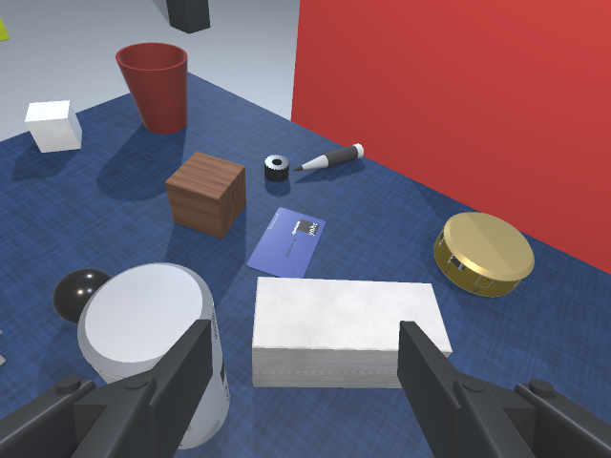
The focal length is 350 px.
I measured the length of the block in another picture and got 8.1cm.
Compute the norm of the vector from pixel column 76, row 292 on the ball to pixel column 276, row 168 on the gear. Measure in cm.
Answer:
22.9cm
